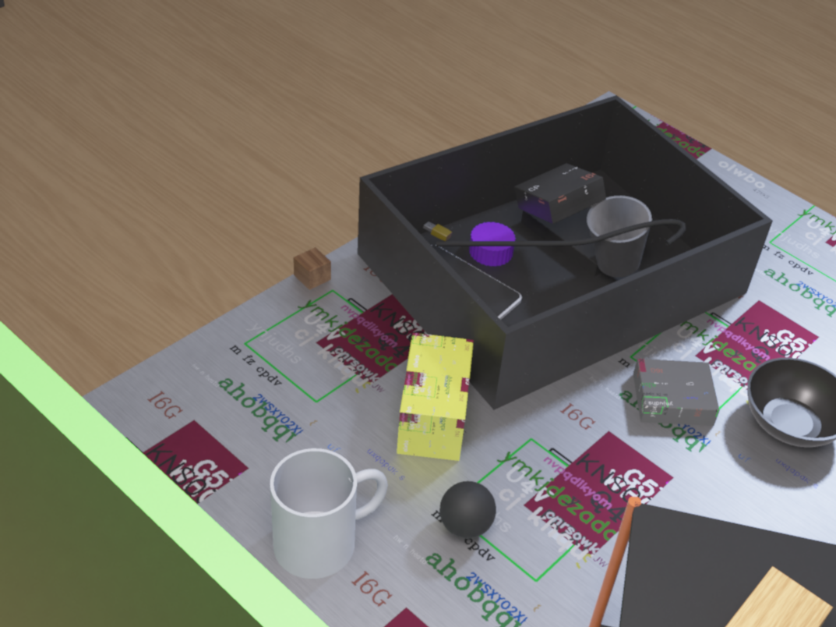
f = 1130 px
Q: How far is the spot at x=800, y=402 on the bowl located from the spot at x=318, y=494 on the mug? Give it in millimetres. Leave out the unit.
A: 572
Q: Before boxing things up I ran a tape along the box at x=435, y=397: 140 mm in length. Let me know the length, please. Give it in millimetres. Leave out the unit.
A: 140
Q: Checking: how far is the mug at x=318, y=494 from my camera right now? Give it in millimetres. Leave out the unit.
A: 1175
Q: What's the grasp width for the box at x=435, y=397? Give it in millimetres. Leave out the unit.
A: 70
